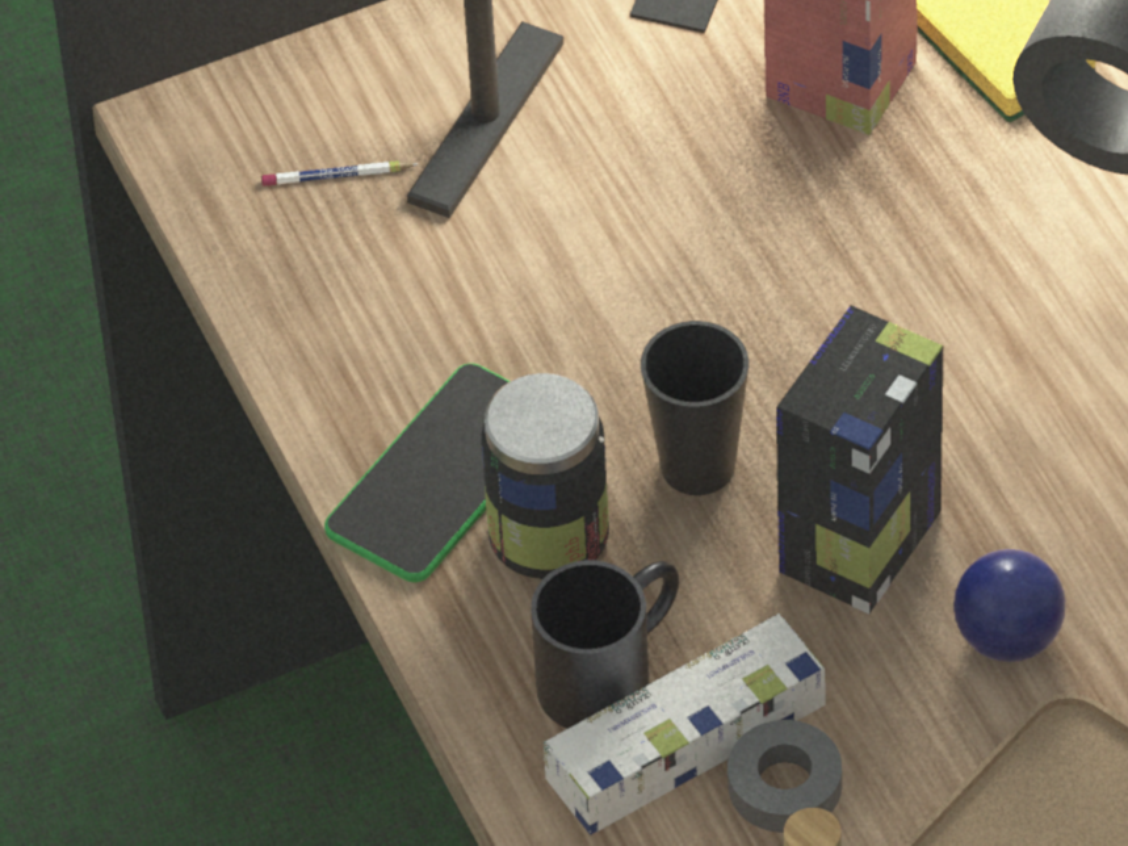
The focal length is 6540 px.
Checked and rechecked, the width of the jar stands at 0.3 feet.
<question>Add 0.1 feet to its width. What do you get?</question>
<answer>Going by the figure you gave, it's 0.4 feet.</answer>
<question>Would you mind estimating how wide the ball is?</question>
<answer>0.3 feet wide.</answer>
